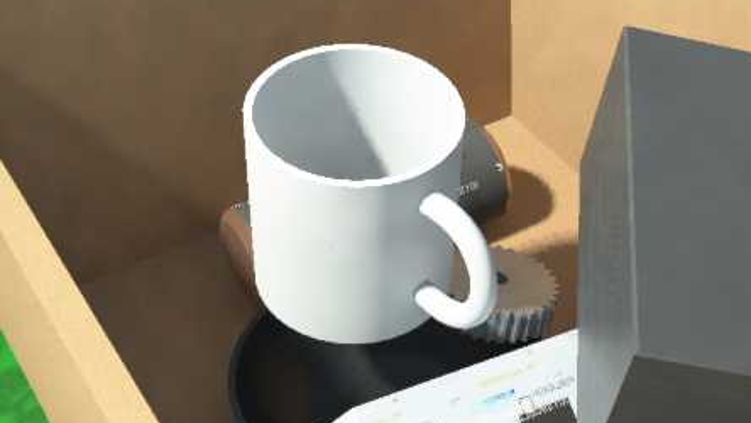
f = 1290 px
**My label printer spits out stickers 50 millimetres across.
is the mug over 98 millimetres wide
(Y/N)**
N

